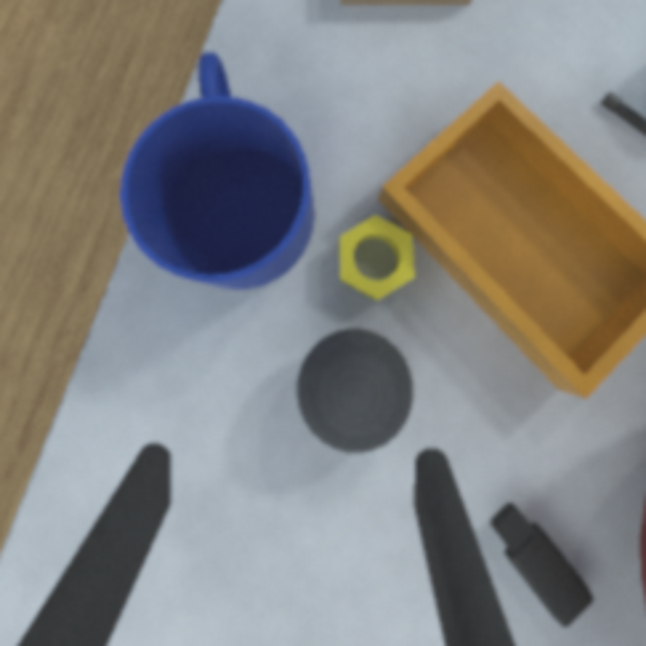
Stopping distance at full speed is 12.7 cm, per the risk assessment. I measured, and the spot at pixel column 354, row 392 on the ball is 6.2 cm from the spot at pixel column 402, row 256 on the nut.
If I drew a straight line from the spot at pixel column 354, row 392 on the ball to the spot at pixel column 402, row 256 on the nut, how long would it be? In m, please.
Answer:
0.062 m
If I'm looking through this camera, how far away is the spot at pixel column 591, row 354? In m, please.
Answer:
approx. 0.248 m
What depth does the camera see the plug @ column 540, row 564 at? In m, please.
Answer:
approx. 0.259 m
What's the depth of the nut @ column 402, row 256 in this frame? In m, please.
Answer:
approx. 0.25 m
